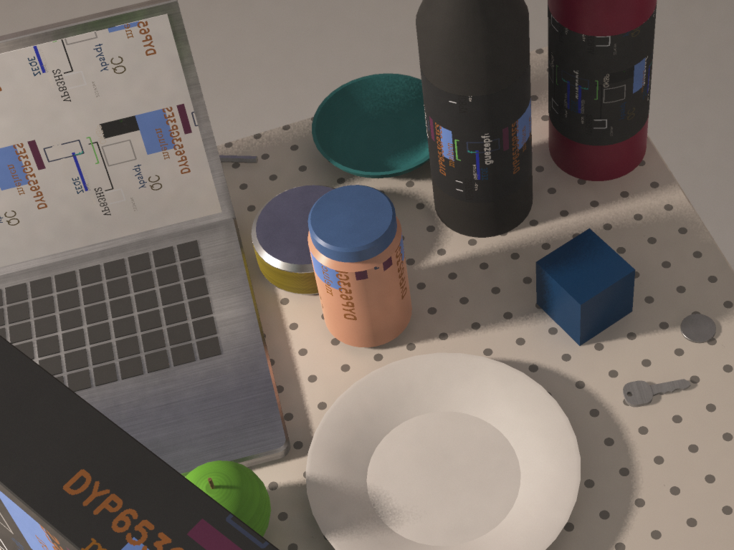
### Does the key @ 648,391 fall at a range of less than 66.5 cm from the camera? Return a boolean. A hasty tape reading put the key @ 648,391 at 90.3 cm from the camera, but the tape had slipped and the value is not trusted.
false

